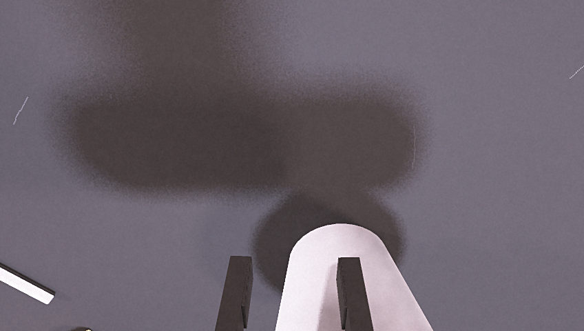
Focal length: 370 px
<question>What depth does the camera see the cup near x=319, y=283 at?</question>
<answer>14.7 centimetres</answer>
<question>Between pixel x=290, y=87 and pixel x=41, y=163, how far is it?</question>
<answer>11.6 centimetres</answer>
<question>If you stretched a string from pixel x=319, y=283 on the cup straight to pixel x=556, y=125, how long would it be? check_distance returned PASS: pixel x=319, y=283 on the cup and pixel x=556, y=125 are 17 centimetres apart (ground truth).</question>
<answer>17 centimetres</answer>
